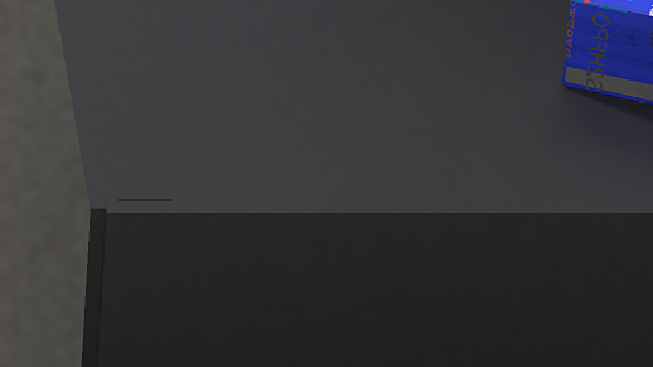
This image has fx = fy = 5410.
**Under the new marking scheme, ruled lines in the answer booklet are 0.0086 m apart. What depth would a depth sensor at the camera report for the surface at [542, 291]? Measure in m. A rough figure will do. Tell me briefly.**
Estimated at 1.3 m.

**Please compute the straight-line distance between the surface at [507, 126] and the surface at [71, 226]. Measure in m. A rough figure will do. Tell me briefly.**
Around 0.1 m, point to point.

